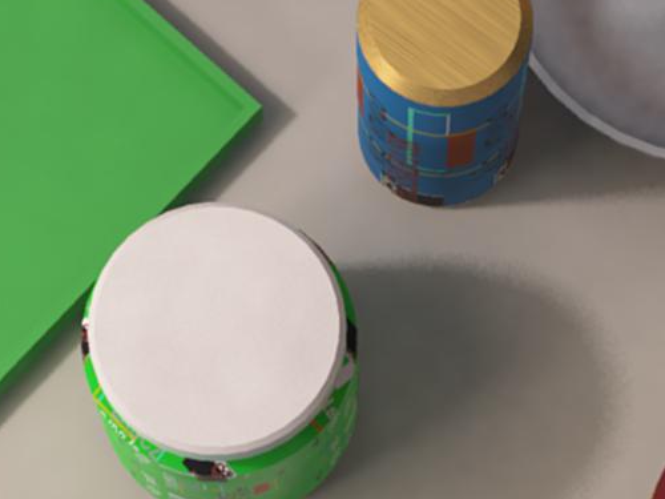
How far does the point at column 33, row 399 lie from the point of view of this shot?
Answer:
121.3 cm
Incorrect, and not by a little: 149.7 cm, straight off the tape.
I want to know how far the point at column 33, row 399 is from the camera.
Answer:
149.7 cm
